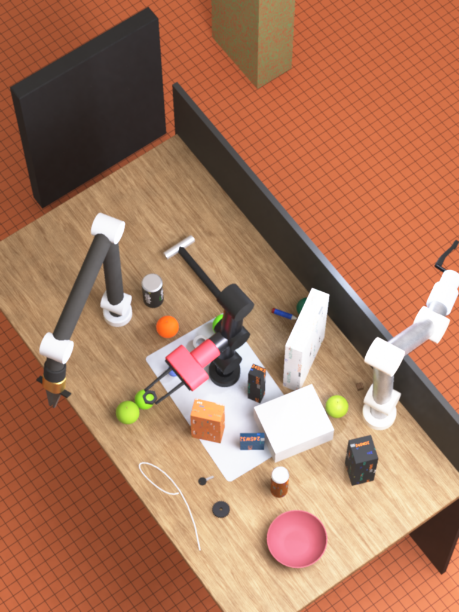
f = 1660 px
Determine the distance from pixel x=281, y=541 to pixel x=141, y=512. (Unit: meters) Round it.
Approx. 1.1 m.
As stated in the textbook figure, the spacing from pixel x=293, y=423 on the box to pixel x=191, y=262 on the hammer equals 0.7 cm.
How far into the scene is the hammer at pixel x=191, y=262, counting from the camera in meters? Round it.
Approx. 5.4 m.
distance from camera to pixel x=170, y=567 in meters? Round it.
Approx. 5.8 m.
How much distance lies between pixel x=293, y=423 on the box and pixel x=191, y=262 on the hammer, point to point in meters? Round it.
That 0.7 cm doesn't fit this picture. I'd estimate 0.7 m.
